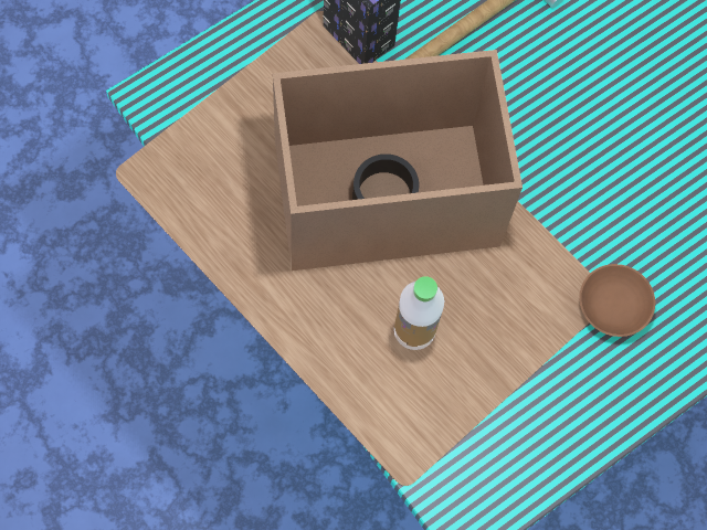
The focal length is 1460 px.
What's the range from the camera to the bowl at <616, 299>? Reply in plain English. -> The z-distance from the camera to the bowl at <616, 299> is 2.05 m.
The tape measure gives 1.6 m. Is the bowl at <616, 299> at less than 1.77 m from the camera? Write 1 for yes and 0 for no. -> 1
